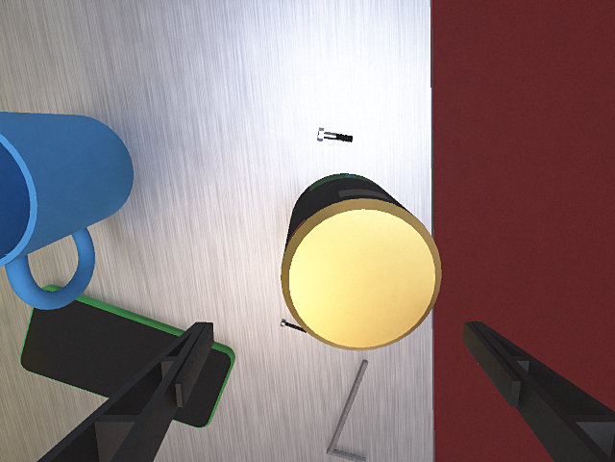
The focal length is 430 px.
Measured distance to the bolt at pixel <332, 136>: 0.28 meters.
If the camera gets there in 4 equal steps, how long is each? Going by the figure you gave, it's 0.07 meters.
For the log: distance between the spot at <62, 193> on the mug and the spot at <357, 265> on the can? Straight line: 0.147 meters.
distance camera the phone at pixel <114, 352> The camera is 0.316 meters from the phone at pixel <114, 352>.
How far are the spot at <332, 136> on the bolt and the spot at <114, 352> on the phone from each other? 0.223 meters
